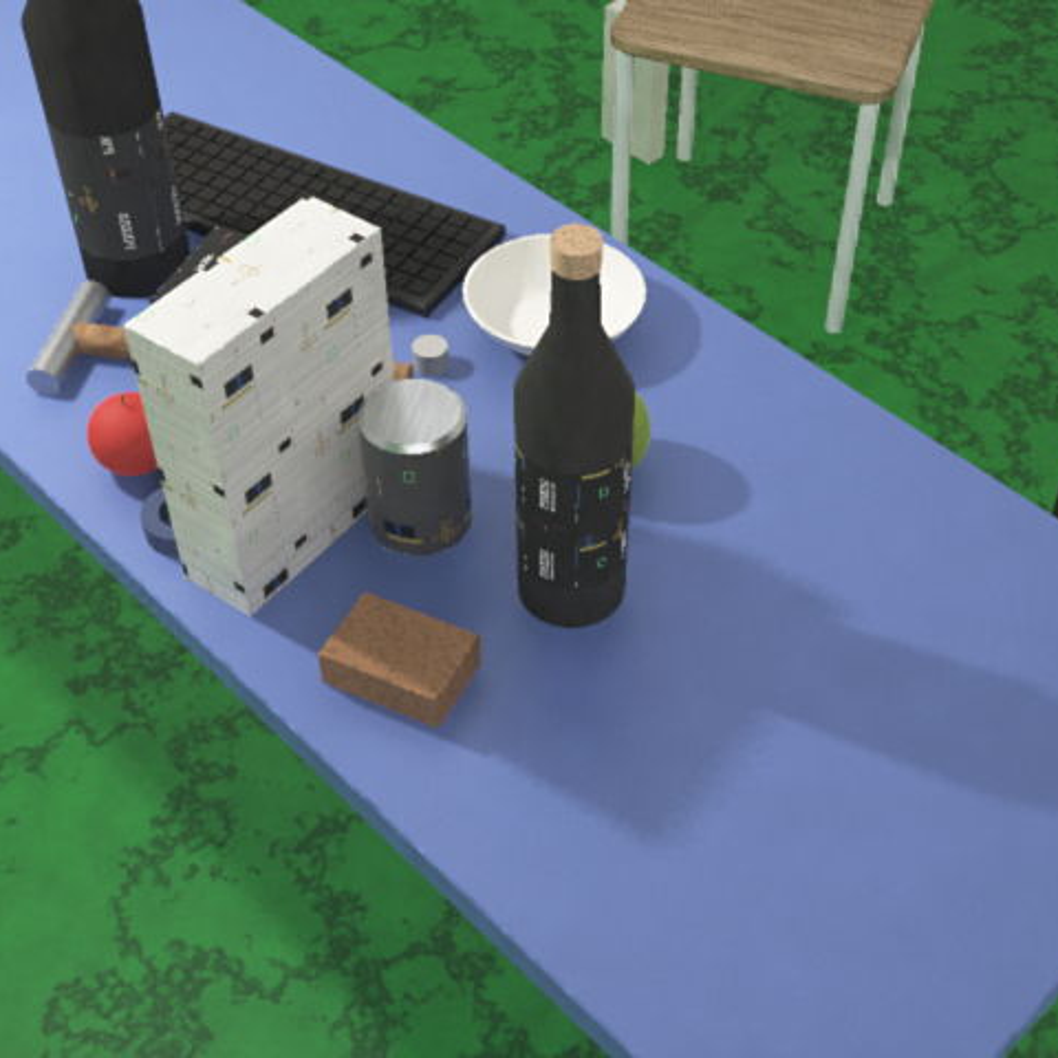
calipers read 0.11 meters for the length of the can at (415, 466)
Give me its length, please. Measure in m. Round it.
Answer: 0.11 meters
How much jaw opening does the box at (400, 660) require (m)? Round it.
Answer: about 0.08 meters
